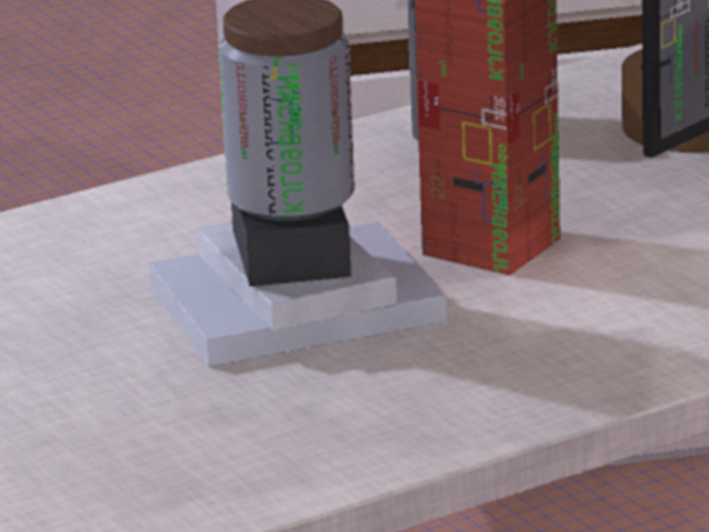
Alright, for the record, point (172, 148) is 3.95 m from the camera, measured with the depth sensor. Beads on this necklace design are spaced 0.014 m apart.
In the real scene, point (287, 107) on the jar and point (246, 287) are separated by 0.11 m, point to point.
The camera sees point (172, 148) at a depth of 3.95 m.
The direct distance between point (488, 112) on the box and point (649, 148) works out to 0.1 m.
